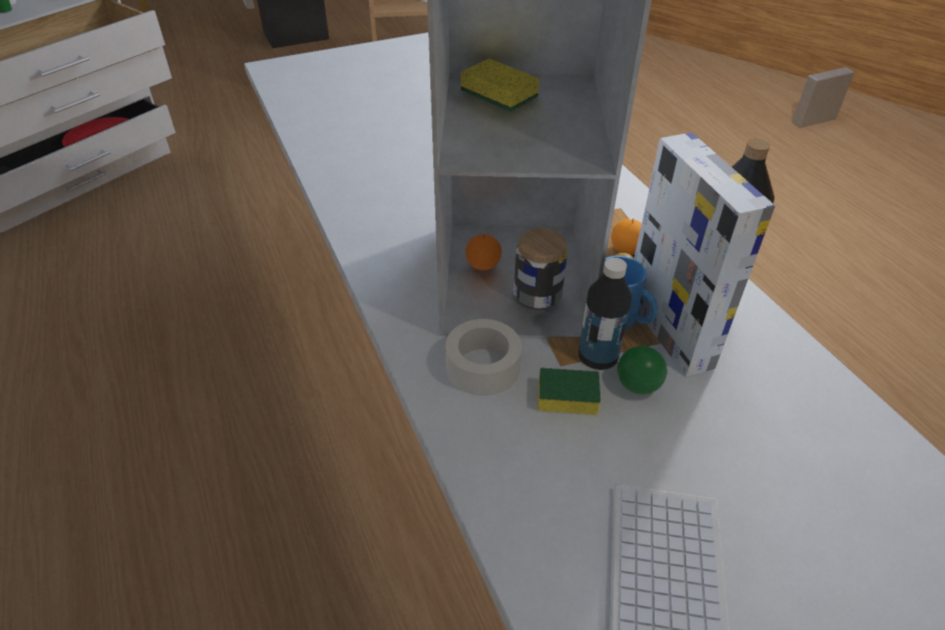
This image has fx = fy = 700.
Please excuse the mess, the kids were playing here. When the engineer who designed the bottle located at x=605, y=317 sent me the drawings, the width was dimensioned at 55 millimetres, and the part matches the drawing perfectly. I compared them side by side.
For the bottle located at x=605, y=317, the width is 55 millimetres.
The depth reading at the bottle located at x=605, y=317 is 894 millimetres.
